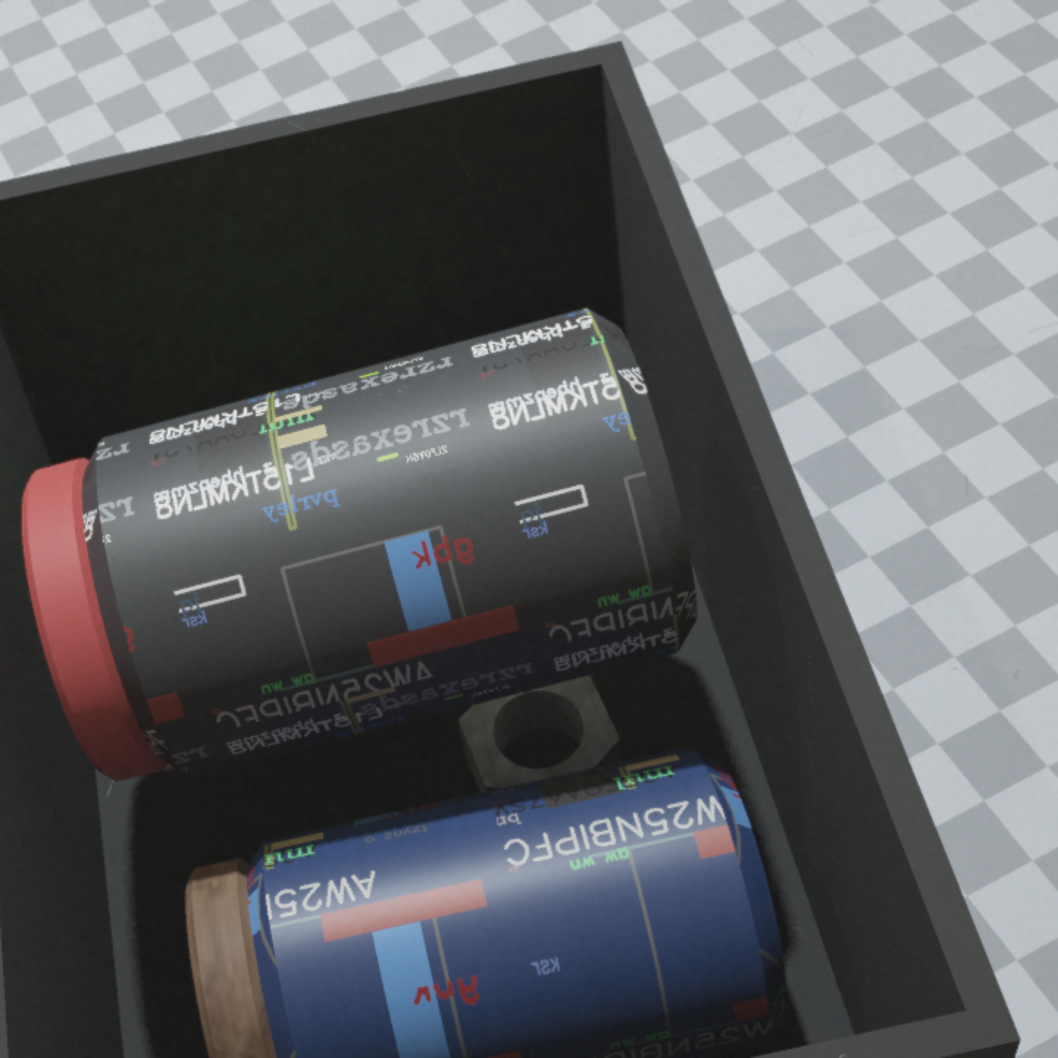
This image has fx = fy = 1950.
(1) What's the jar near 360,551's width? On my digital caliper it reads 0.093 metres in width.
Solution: 0.093 metres
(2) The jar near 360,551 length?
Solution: 0.163 metres
